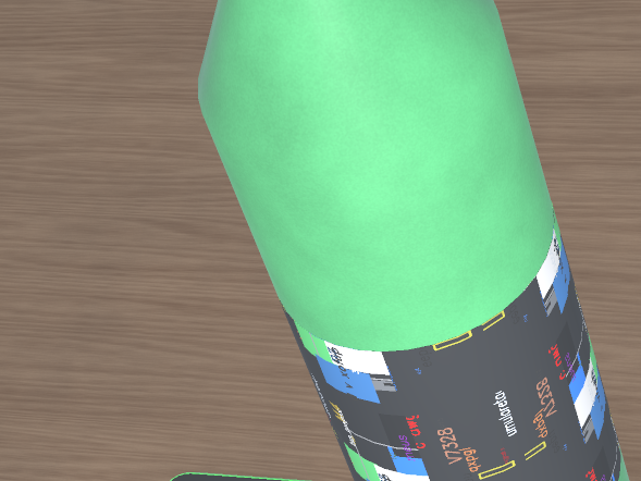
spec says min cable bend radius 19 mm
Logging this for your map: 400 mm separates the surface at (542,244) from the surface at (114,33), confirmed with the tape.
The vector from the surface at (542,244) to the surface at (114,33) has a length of 400 mm.
